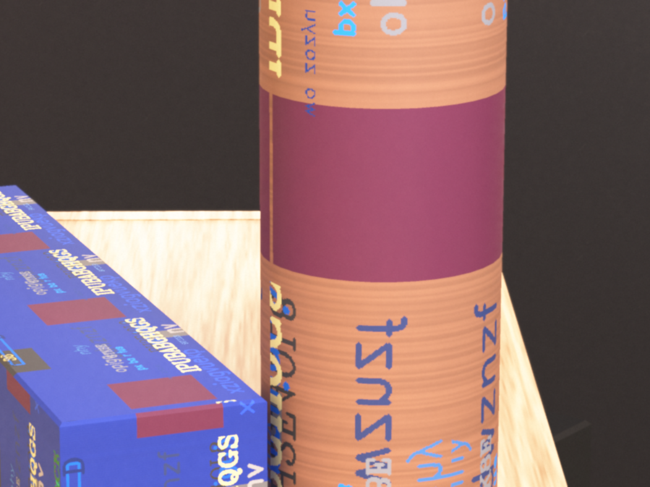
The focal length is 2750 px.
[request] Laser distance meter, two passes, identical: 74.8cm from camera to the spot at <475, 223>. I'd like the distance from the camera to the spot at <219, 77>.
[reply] 536.5cm
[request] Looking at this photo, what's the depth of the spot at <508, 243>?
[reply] 528.2cm
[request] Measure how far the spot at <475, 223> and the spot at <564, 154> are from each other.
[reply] 448cm
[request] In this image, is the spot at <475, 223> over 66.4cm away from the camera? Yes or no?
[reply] yes
